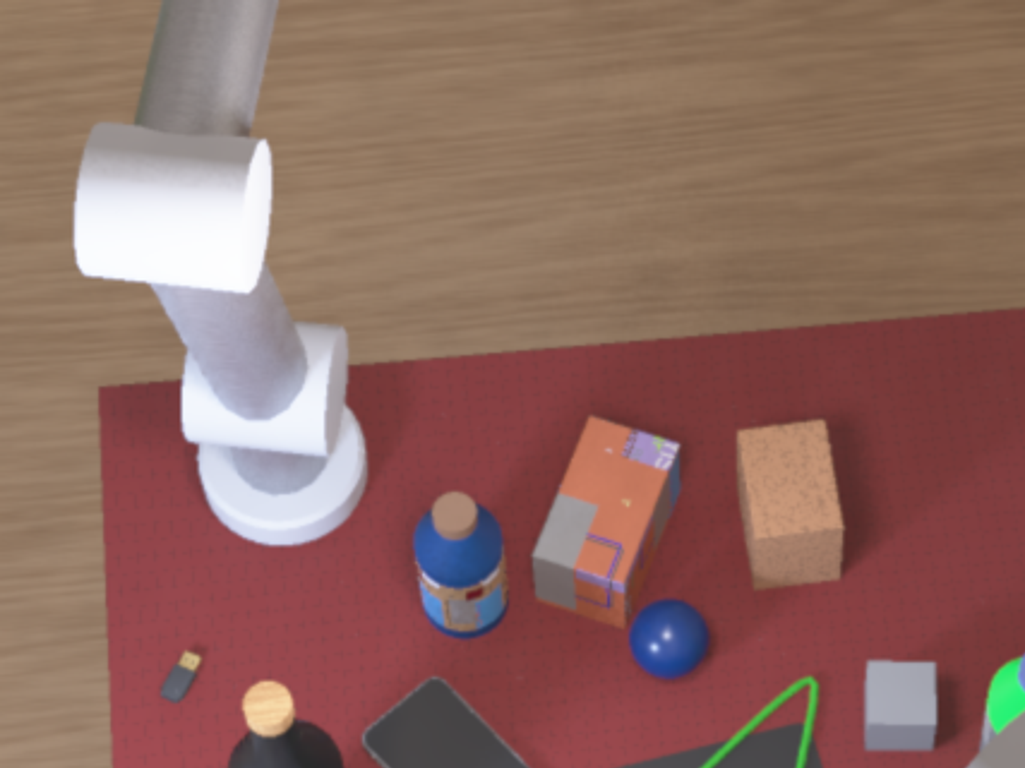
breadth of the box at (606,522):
8 cm.
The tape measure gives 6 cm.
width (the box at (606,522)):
6 cm.
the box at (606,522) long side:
10 cm.
